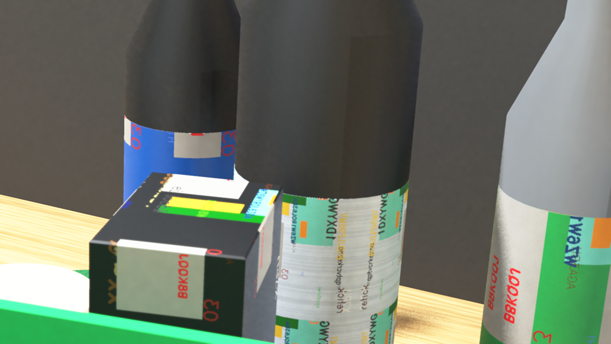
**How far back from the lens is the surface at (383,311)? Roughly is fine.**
The camera is 56 cm from the surface at (383,311).

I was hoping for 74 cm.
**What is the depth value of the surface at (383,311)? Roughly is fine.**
Maybe 56 cm.

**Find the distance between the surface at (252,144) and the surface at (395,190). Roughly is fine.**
7 cm

